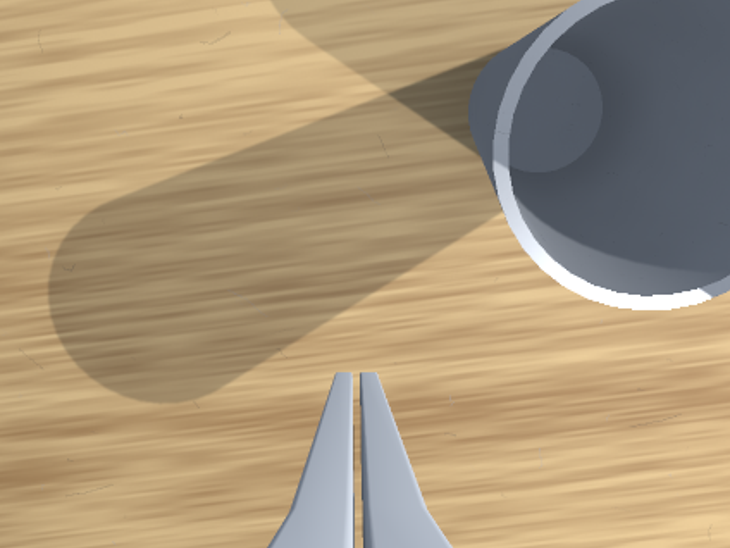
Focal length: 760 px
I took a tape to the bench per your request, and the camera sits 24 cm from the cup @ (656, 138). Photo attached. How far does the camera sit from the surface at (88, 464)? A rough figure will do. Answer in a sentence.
The surface at (88, 464) sits 33 cm from the camera.
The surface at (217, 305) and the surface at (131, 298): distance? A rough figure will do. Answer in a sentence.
The surface at (217, 305) and the surface at (131, 298) are 3 cm apart.
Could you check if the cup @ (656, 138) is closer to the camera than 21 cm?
Nope.
